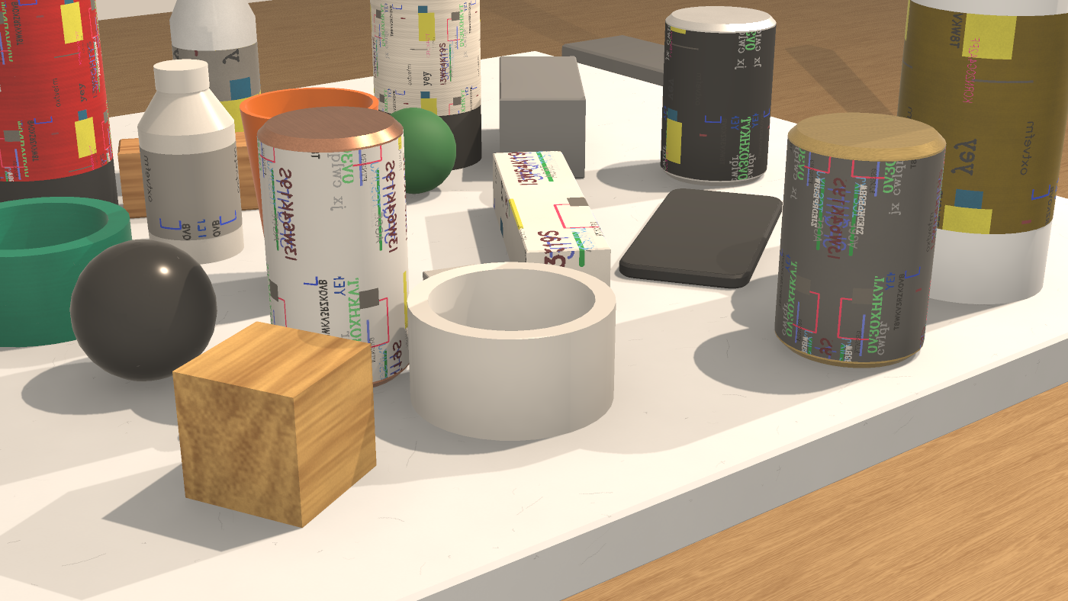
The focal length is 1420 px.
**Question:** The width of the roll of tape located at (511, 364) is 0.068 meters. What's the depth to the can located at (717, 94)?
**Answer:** 0.698 meters

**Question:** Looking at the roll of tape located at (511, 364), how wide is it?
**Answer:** 0.068 meters

